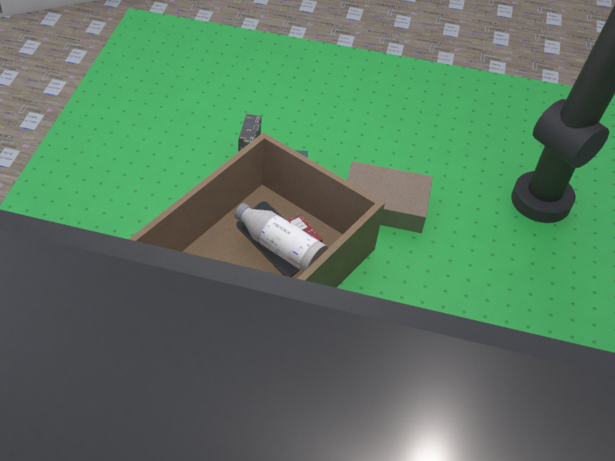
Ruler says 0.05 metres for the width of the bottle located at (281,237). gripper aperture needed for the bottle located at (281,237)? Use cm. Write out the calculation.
Actual size = 5.0 cm (as stated)
No estimate is needed, so the answer is 5.0 cm.
